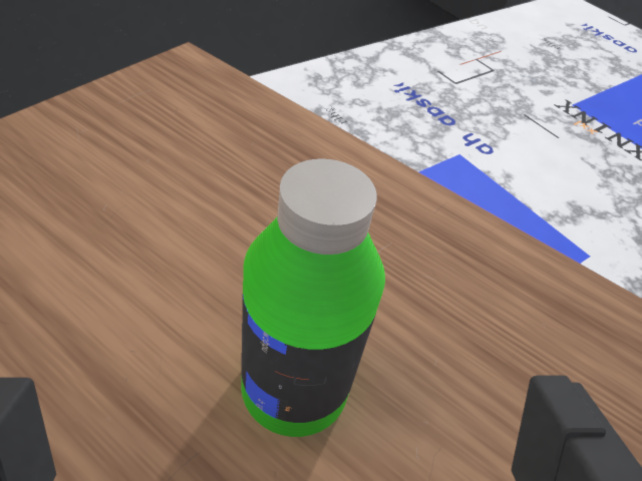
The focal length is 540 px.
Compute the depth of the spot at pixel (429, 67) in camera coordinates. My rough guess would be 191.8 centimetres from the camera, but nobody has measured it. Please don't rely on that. about 48 centimetres
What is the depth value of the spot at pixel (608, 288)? about 32.4 centimetres
